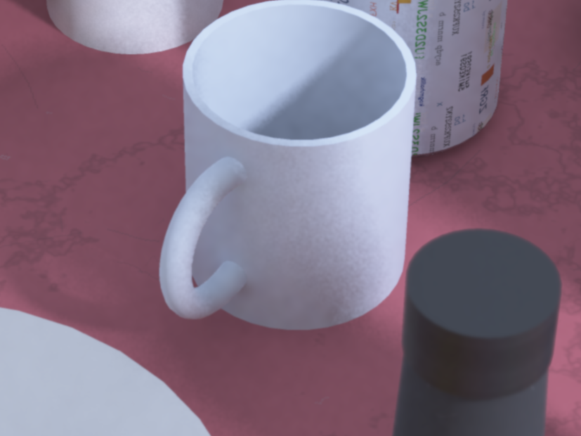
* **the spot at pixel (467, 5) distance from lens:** 76.5 centimeters
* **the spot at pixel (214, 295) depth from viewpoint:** 72.2 centimeters
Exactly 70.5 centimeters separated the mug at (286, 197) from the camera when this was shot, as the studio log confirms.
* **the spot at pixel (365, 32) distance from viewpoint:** 74.1 centimeters
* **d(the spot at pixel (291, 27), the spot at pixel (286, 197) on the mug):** 7.2 centimeters
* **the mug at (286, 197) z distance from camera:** 70.5 centimeters
